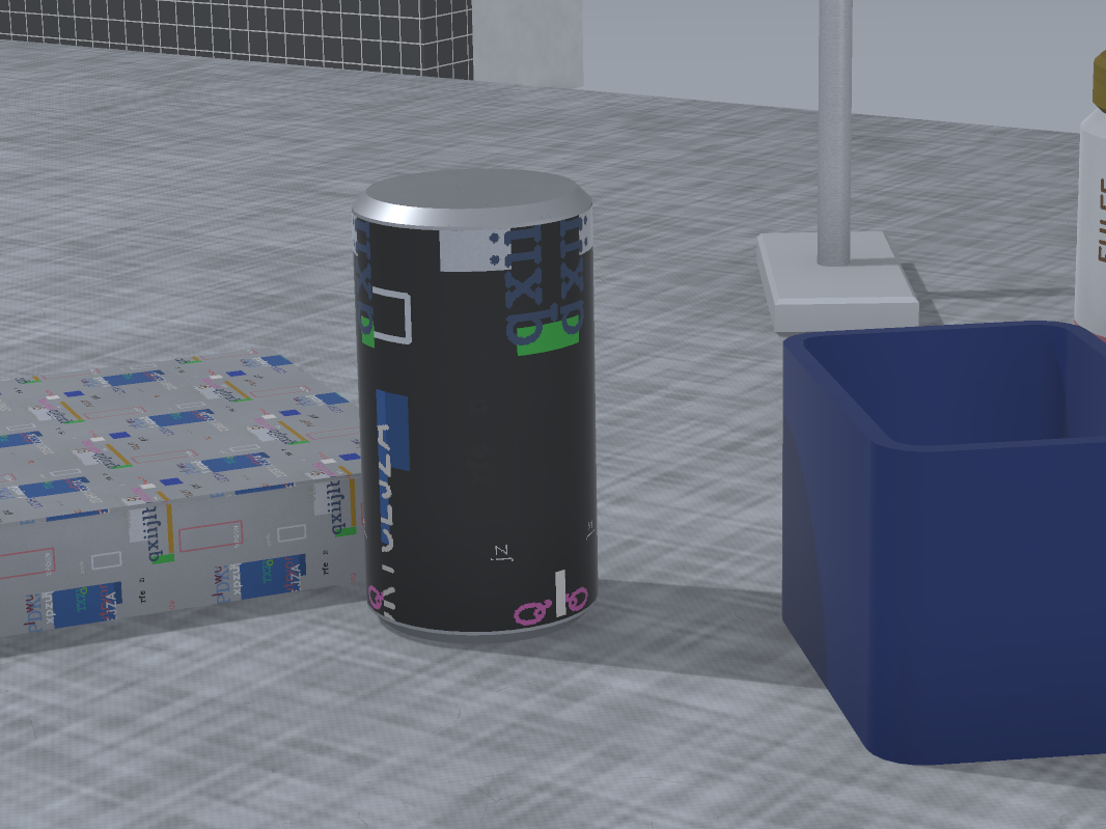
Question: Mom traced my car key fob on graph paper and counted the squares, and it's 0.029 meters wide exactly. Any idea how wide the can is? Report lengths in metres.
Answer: About 0.065 meters

